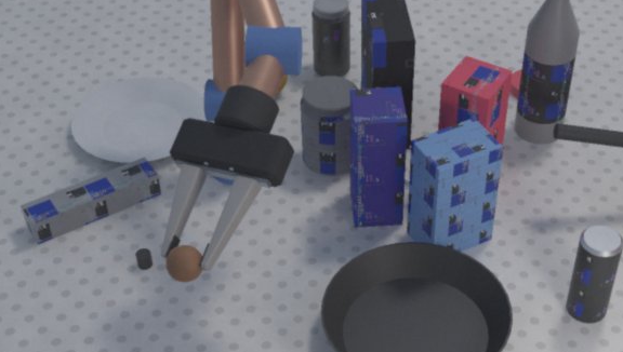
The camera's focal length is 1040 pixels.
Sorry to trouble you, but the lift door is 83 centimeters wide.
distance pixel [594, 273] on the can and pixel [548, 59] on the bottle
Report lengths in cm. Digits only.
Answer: 36.9
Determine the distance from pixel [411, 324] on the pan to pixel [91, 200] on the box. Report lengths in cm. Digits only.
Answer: 48.2
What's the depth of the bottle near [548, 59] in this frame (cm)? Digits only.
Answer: 148.4
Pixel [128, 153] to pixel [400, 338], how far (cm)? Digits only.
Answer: 53.4
